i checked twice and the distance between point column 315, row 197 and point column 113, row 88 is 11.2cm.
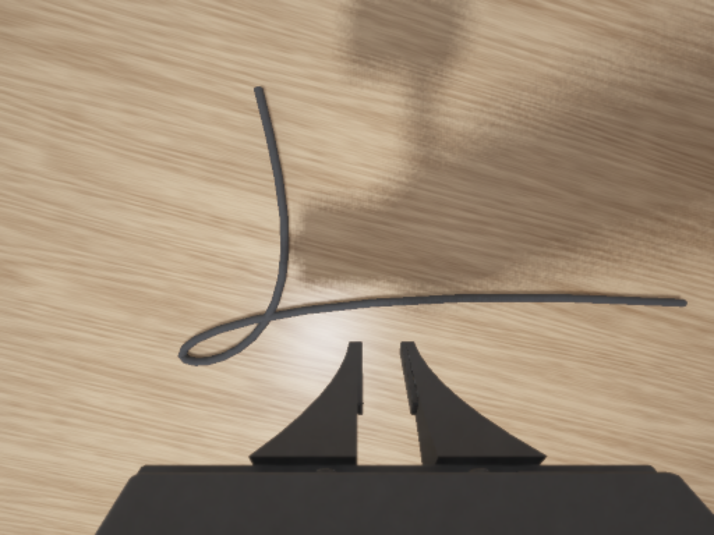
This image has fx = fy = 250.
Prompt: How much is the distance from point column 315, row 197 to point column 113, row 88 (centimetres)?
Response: 11.2cm

